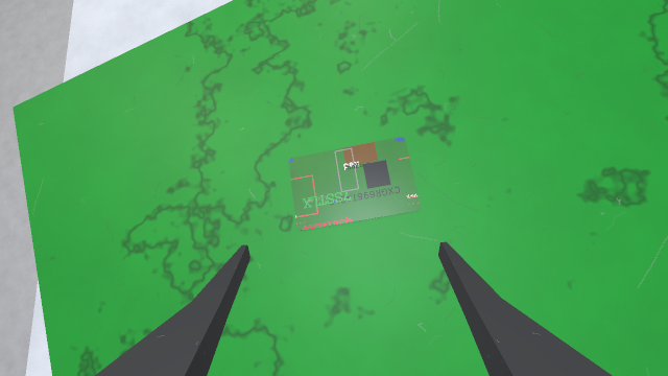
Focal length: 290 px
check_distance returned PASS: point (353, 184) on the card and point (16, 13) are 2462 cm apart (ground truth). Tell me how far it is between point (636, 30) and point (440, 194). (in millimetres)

~180mm

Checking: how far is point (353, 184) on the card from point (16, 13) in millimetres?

About 2462mm, going by the photo. Is 2462 cm a typo?

